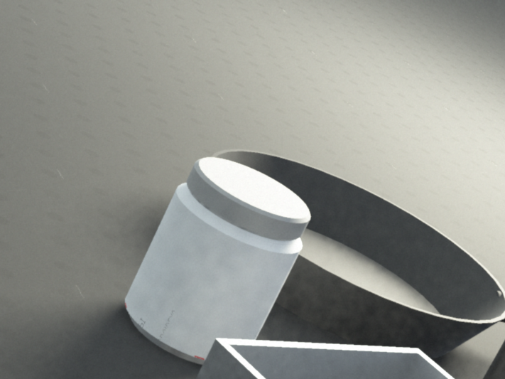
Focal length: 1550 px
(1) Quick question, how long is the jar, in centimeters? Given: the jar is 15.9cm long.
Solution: 15.9cm
